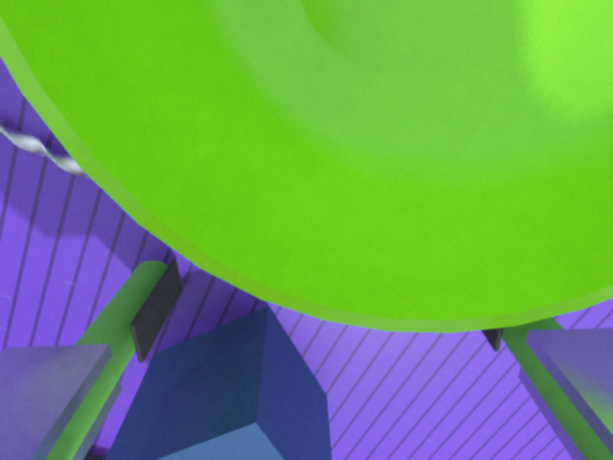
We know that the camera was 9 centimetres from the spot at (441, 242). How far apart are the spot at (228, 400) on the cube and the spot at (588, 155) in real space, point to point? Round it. about 10 centimetres
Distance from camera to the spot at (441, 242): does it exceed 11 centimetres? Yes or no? no
